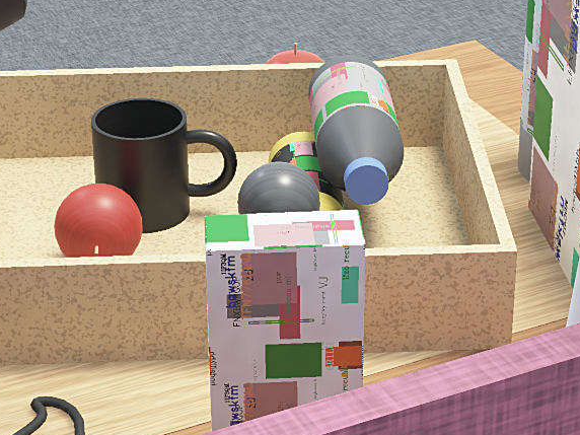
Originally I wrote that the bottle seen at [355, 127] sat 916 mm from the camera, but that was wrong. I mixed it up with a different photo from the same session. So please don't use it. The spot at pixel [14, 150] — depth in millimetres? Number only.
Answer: 1445
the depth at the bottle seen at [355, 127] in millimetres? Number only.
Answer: 1272
